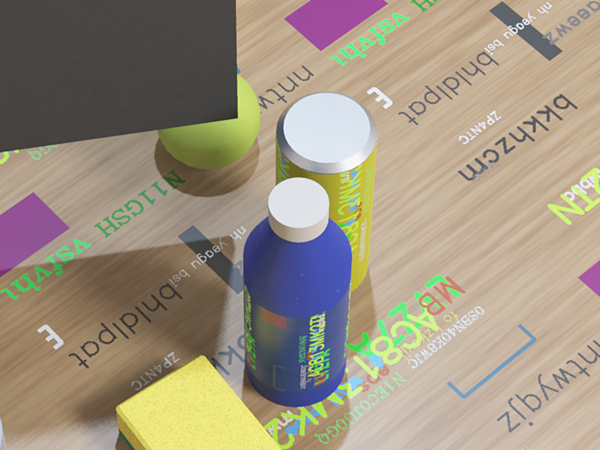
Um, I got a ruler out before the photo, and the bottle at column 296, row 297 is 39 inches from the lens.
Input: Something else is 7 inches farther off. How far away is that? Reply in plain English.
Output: That comes to 46 inches.
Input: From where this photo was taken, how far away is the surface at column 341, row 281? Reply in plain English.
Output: The range from the camera to the surface at column 341, row 281 is 39.3 inches.
